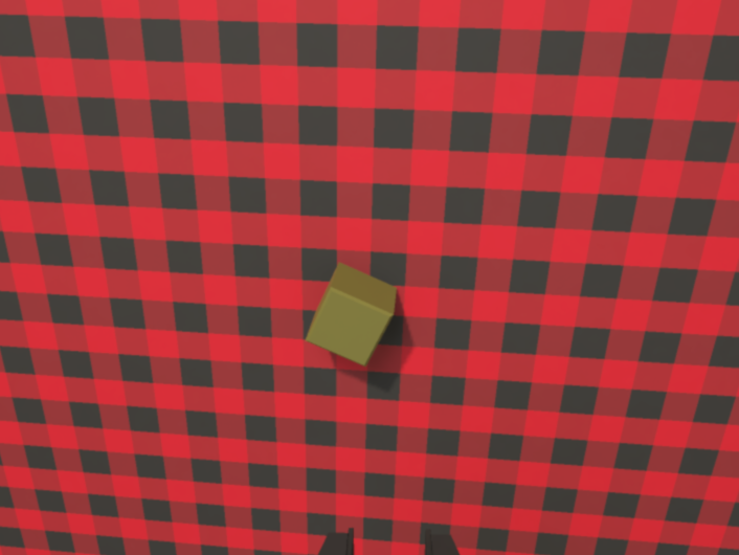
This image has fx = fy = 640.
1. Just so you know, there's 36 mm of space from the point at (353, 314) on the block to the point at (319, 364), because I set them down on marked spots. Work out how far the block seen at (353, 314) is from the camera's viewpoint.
171 mm.
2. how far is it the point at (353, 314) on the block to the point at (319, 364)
The answer is 36 mm.
